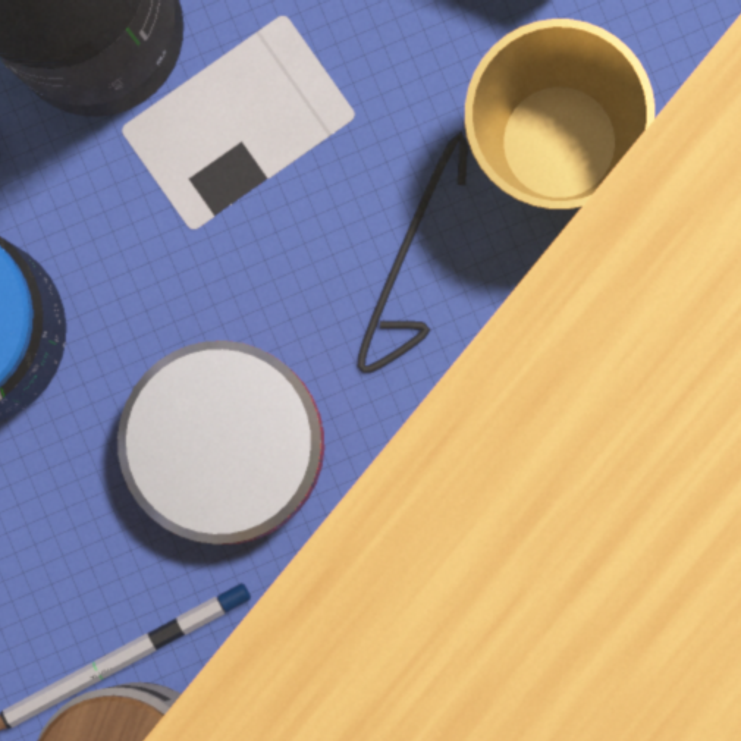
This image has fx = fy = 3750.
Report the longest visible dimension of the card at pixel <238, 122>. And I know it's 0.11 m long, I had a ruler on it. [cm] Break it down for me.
Physical size ~ 11.0 cm (given)
No estimate is needed, so the answer is 11.0 cm.
